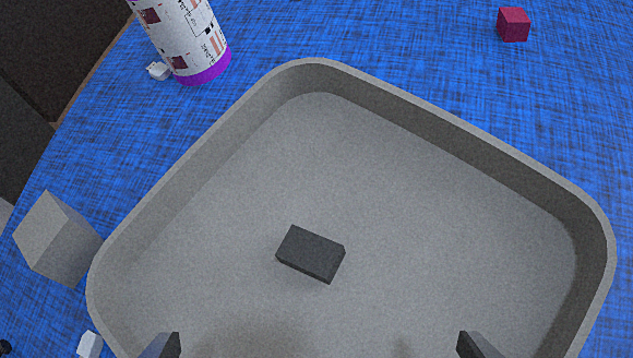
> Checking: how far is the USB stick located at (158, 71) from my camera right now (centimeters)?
~37.6cm.
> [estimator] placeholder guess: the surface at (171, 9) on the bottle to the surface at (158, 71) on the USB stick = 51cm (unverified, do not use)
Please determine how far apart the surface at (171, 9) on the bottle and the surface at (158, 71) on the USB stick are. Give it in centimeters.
~10.2cm.
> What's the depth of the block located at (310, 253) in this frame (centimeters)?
~23.9cm.
